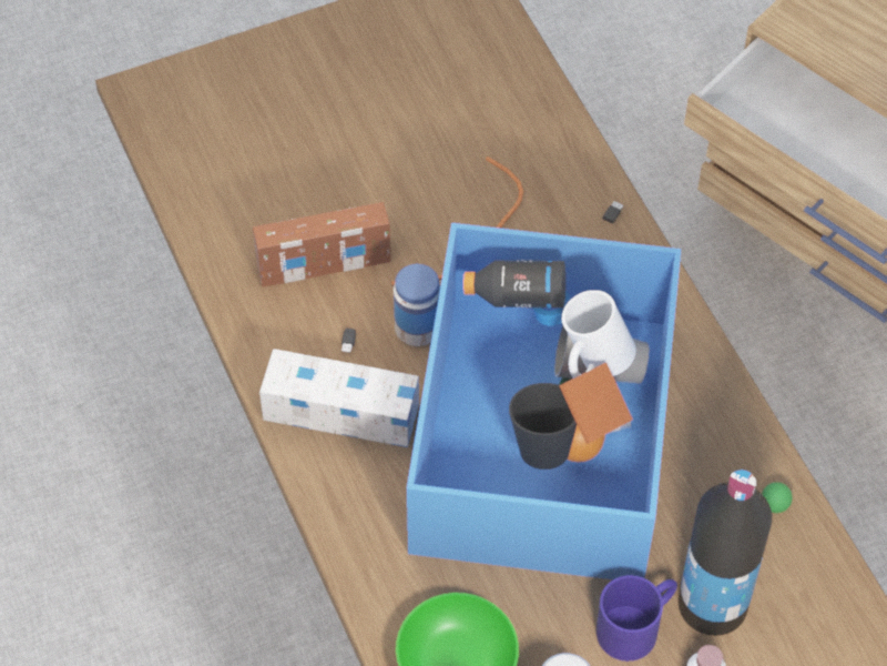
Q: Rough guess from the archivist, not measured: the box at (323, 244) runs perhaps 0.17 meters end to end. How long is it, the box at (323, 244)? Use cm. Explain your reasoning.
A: Distance: about 290.4 cm
Edge pixels: (256, 257), (389, 231)
Size in pixels = sqrt((389 - 256)^2 + (257 - 231)^2) = 136 px
Focal length: about 2150 px
Real size = distance * size in pixels / focal length = 290.4 * 136 / 2150 = 18.4 cm
